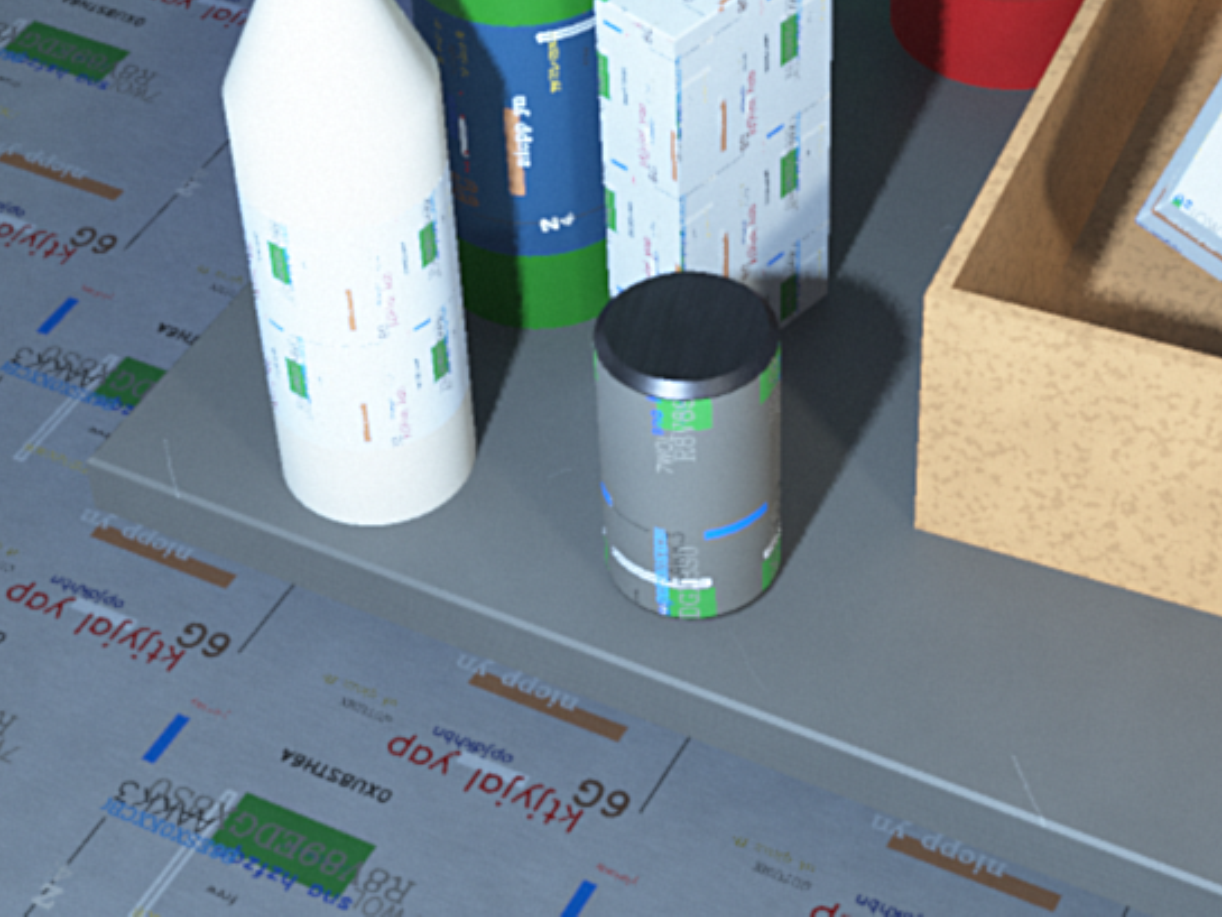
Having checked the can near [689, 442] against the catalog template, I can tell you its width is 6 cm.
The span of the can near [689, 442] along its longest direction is 12.3 cm.
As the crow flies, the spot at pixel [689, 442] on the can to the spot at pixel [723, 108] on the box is 13.4 cm.
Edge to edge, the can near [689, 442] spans 6 cm.
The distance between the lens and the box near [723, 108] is 108.2 cm.
